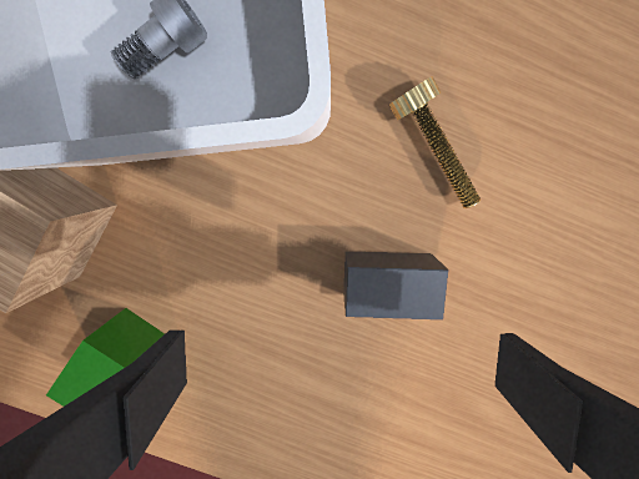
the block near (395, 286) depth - 7.3 inches
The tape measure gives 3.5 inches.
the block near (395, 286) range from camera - 3.5 inches
